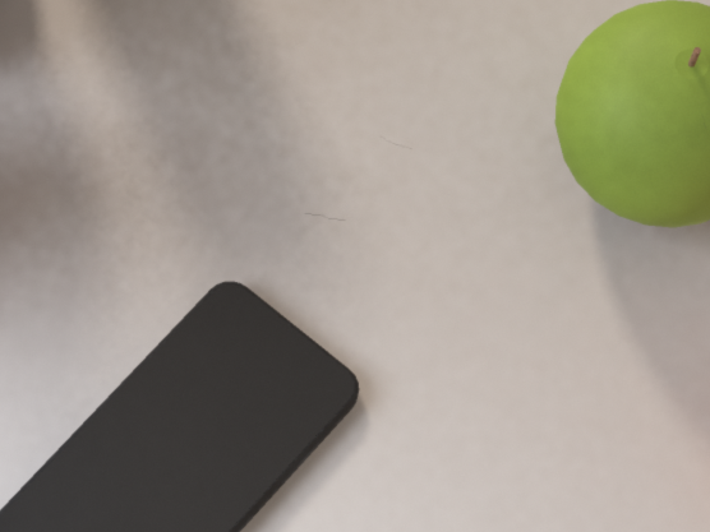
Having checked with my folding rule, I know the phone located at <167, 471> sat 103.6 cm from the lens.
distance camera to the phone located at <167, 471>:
103.6 cm
